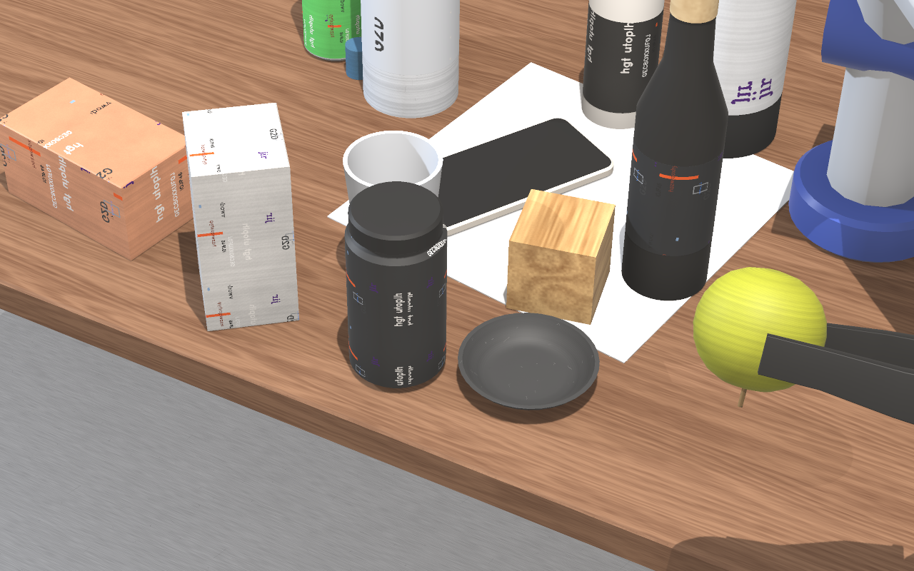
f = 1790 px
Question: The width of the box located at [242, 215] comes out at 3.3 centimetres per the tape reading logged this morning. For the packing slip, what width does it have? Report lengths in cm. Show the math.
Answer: True size ≈ 3.3 cm (from the question)
There's nothing to calculate: the width is 3.3 cm.
